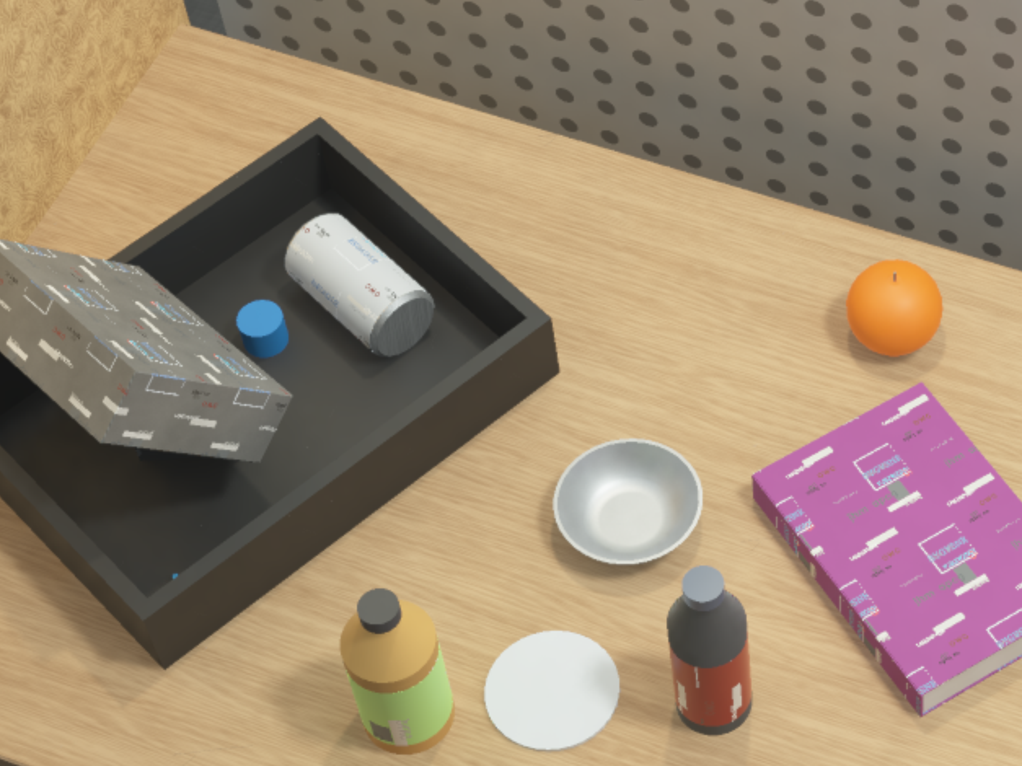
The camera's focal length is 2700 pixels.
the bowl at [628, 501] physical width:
0.12 meters
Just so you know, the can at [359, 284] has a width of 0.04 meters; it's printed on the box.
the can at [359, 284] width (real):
0.04 meters
